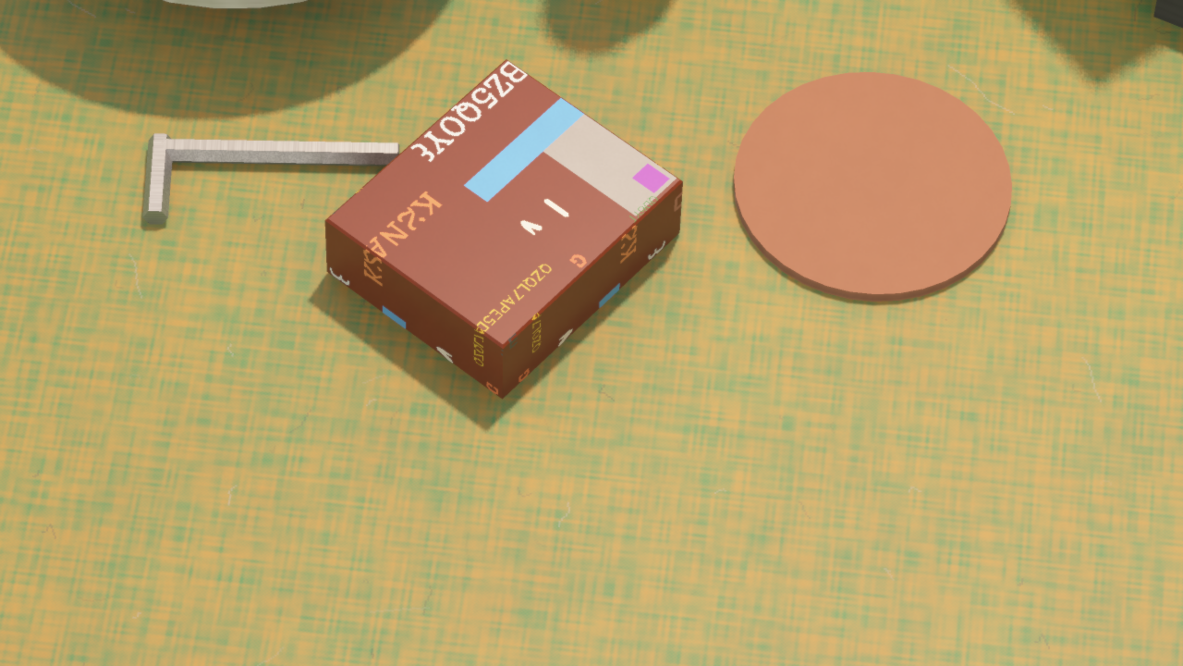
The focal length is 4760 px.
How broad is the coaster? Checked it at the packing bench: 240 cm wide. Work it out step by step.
240 cm can't be right, so I'll go by the picture.
Distance ≈ 153.8 cm
Edges: (735, 173), (1010, 200)
Apparent size = √((1010 - 735)² + (200 - 173)²) = 276 px
True size = distance × apparent size / focal length = 153.8 × 276 / 4760 = 8.9 cm
